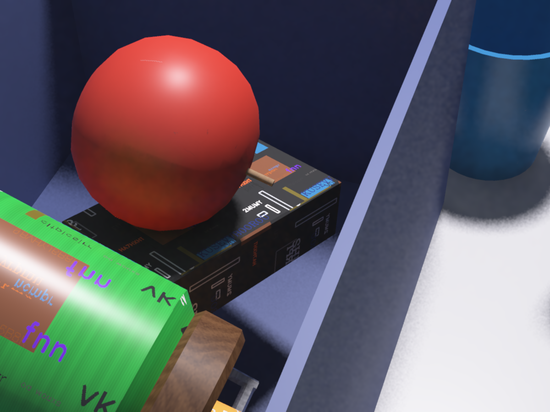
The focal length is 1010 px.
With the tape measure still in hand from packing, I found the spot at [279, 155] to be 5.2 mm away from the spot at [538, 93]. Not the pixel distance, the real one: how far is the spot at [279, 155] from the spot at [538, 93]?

It looks closer to 141 mm, so I'd double-check that 5.2 mm.

